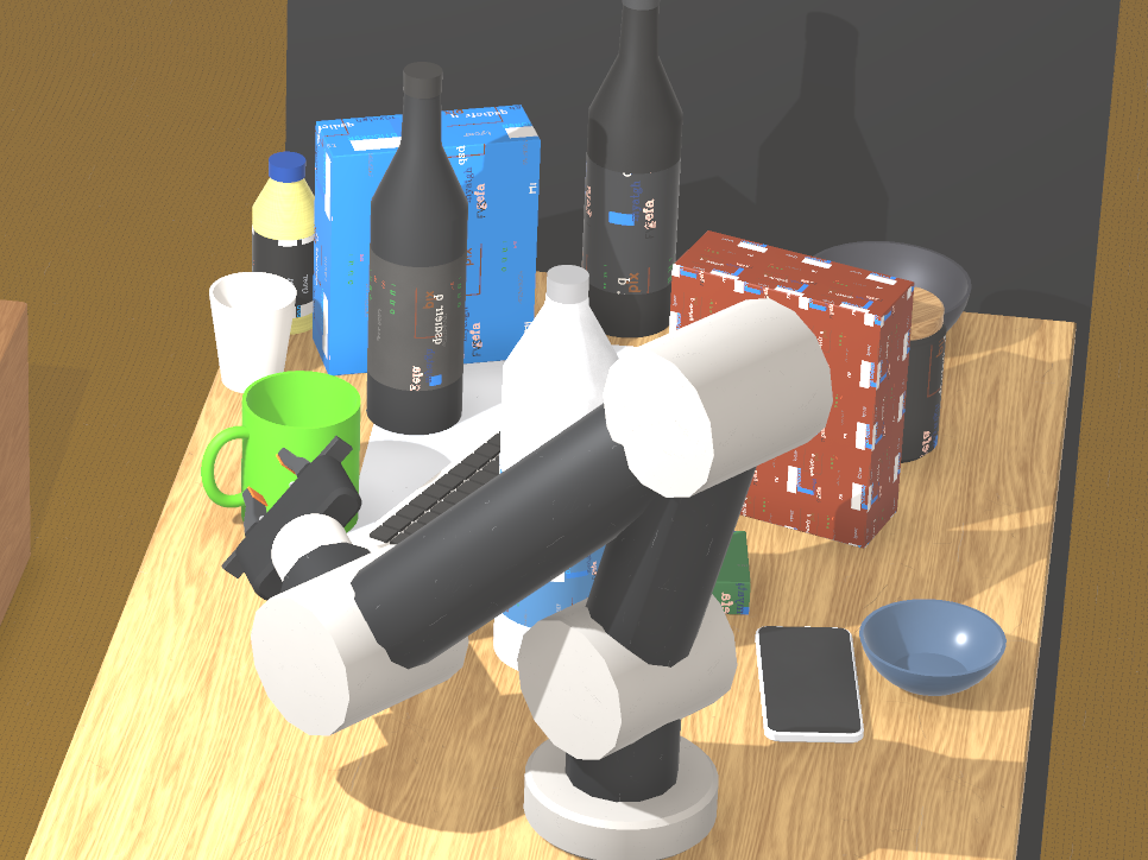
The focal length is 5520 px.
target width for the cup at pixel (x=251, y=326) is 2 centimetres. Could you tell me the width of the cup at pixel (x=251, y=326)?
6 centimetres
